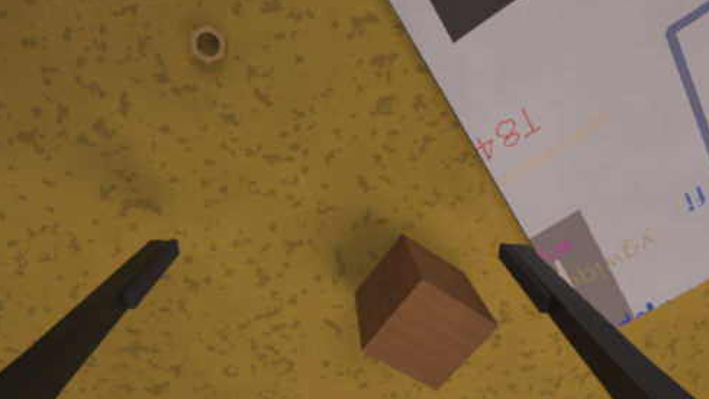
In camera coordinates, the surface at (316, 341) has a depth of 158 millimetres.
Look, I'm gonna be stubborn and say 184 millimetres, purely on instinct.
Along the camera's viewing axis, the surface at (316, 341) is 158 millimetres out.
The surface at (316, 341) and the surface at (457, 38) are 125 millimetres apart.
